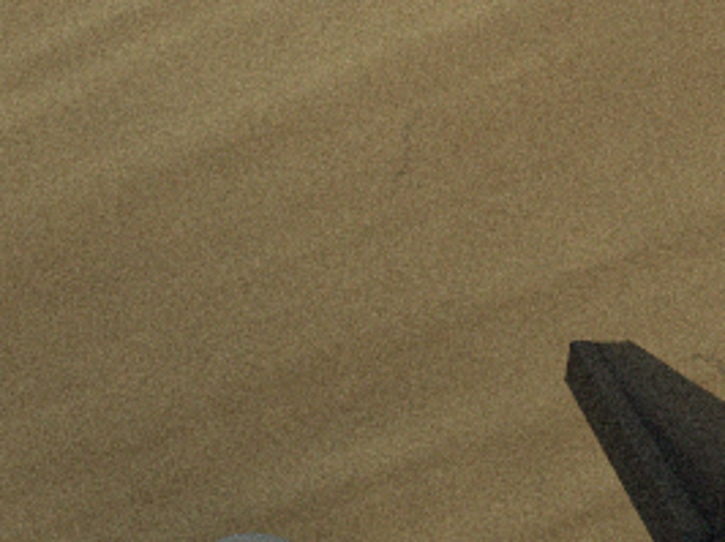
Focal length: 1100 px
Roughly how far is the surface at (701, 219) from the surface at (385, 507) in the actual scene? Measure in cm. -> Approximately 4.9cm.
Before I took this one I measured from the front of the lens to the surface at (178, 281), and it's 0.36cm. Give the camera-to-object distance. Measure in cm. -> 0.36cm can't be right. It looks like about 13.3cm.
